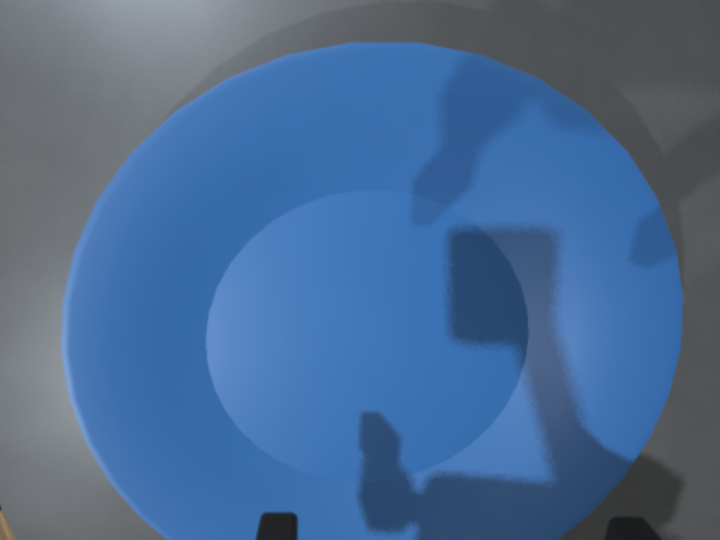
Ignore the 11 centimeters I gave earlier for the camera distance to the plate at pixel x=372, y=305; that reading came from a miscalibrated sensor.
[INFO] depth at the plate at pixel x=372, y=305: 20.2 centimeters
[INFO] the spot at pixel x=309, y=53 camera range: 15.5 centimeters
